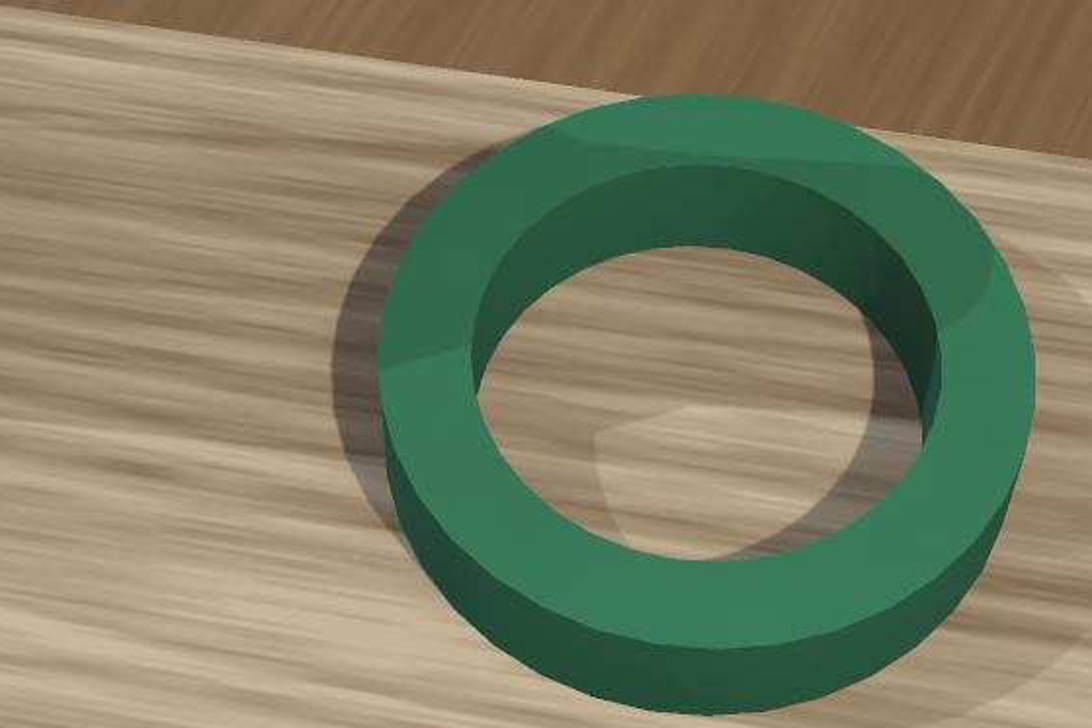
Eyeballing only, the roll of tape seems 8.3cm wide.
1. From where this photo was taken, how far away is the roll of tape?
Close to 47.2cm.
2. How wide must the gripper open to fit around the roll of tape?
roughly 10.4cm
